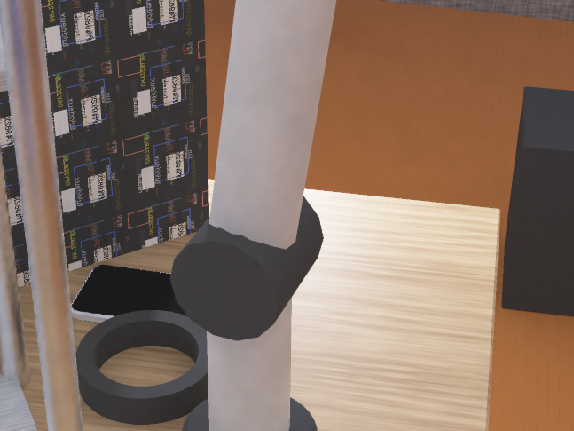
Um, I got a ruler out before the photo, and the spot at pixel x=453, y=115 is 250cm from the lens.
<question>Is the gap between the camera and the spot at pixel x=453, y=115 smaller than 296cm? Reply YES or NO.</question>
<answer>YES</answer>
